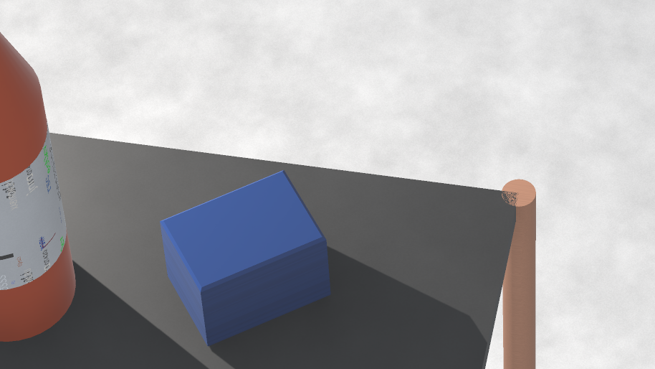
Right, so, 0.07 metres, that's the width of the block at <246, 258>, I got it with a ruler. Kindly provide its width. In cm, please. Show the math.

Actual size ≈ 7.0 cm (given)
There's nothing to calculate: the width is 7.0 cm.
